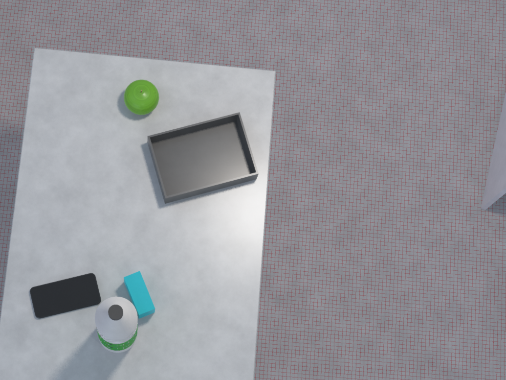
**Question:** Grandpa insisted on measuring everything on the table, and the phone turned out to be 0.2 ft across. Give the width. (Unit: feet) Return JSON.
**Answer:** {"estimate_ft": 0.2}

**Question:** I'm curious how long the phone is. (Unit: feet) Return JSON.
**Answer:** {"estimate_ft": 0.4}

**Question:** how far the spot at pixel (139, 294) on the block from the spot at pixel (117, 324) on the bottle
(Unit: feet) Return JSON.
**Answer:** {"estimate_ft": 0.7}

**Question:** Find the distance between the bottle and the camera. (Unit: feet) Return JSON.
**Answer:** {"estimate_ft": 6.8}

